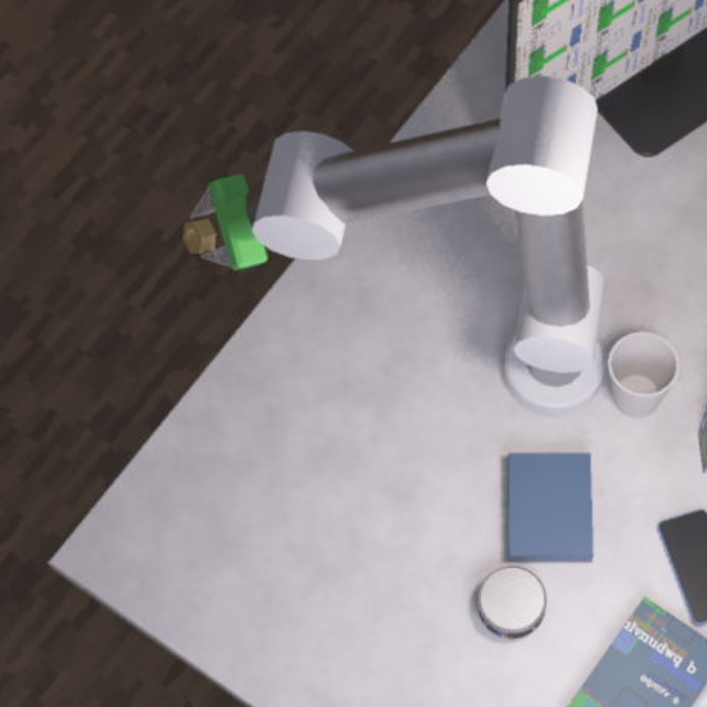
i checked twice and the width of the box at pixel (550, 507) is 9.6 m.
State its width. About 0.1 m, going by the photo. Is 9.6 m a typo?
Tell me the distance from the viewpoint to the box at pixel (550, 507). Close to 2.25 m.
